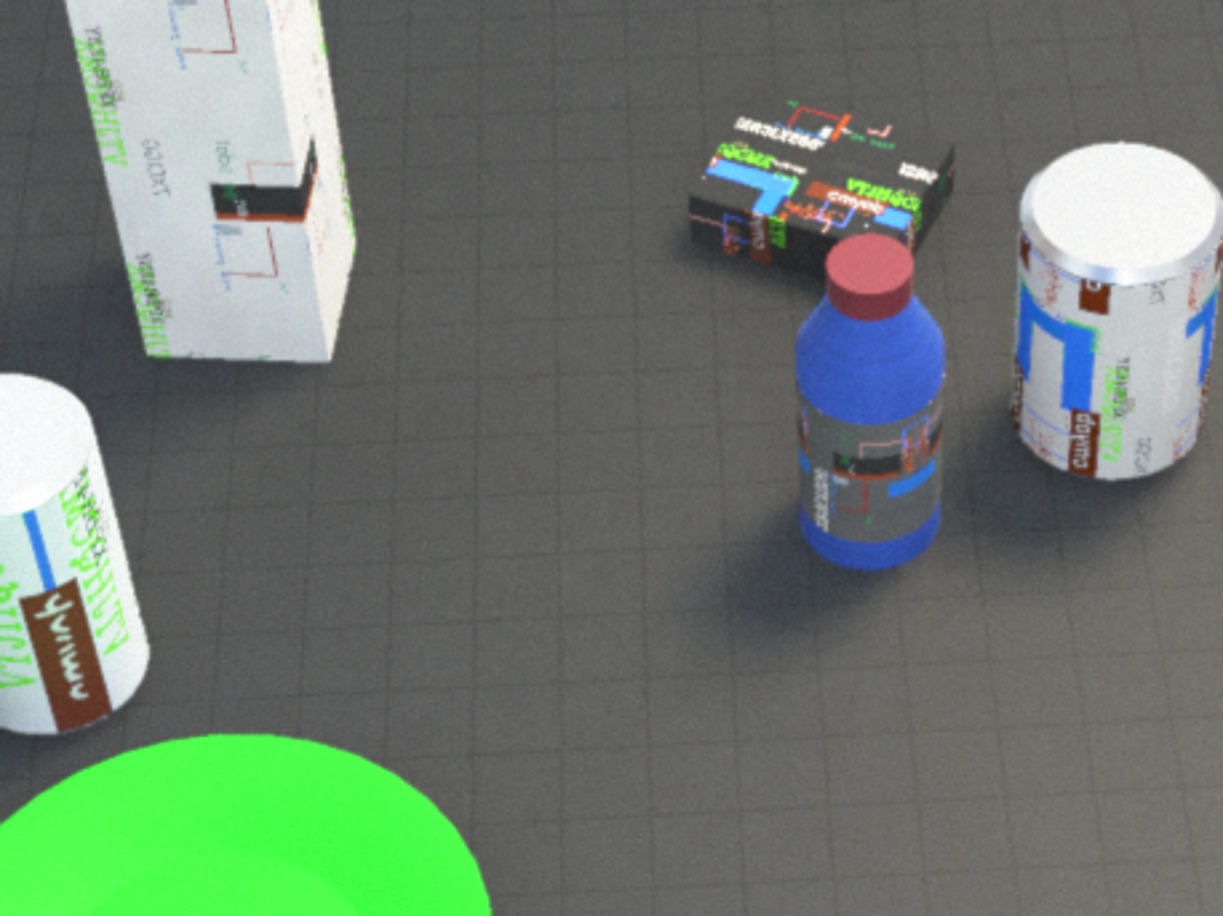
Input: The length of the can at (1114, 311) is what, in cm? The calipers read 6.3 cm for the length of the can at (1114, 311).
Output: 6.3 cm
